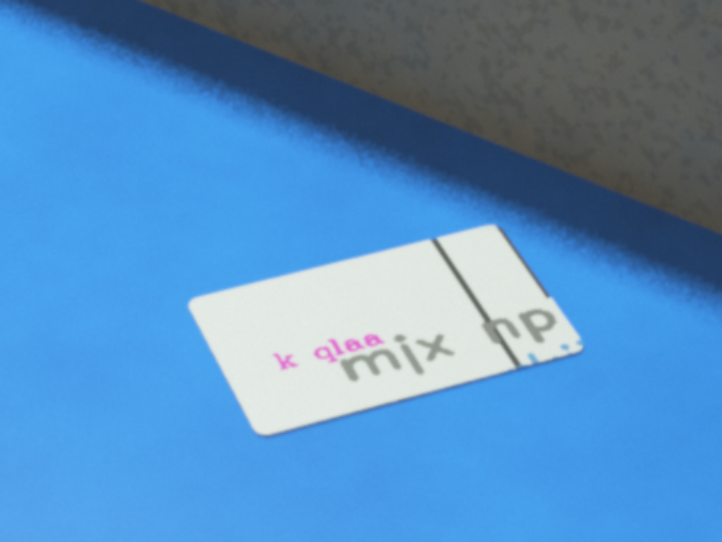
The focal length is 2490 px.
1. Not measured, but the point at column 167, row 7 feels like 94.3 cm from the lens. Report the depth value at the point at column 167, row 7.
Approx. 72.9 cm
